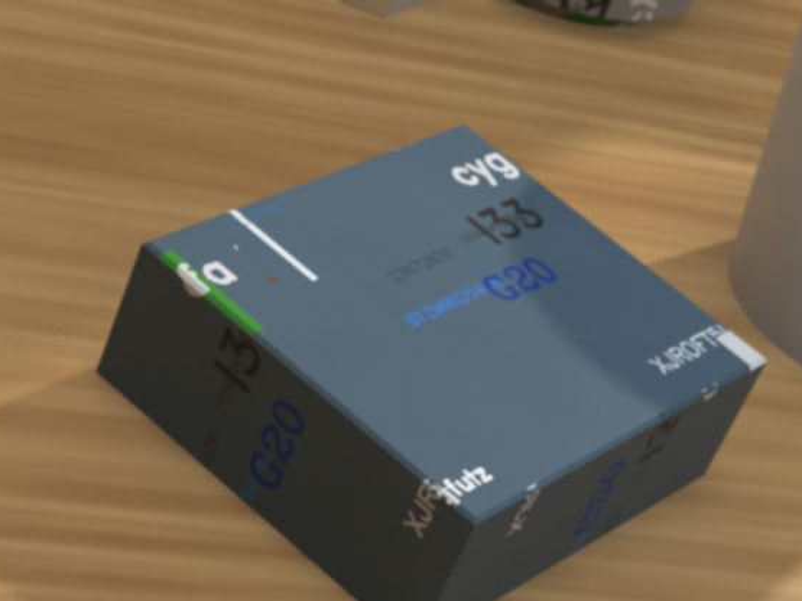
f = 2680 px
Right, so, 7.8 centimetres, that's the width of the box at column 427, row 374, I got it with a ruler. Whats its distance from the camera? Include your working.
Real span = 7.8 cm (your figure)
Endpoints: (247, 205), (615, 527)
Apparent span = sqrt((615 - 247)^2 + (527 - 205)^2) = 489 px
Distance = focal length * real span / apparent span = 2680 * 7.8 / 489 = 42.7 cm
